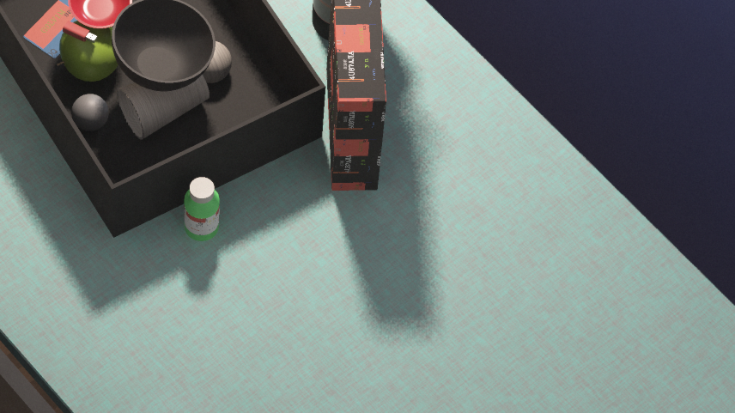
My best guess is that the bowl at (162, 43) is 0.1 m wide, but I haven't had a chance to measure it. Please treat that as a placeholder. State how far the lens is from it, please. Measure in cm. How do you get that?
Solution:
Actual size ≈ 12.7 cm
Edge pixels: (126, 6), (197, 78)
Size in pixels = √((197 − 126)² + (78 − 6)²) = 101 px
Focal length ≈ 3270 px
Distance = focal length × actual size ÷ size in pixels = 3270 × 12.7 ÷ 101 = 411.2 cm
